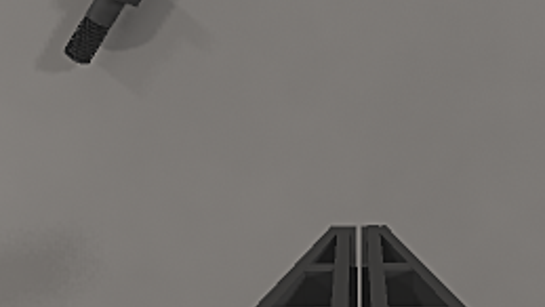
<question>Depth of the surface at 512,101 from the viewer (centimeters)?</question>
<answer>Somewhere near 16.6 cm.</answer>
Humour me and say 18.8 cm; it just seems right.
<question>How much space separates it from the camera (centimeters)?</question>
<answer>Depth: 16.6 cm.</answer>
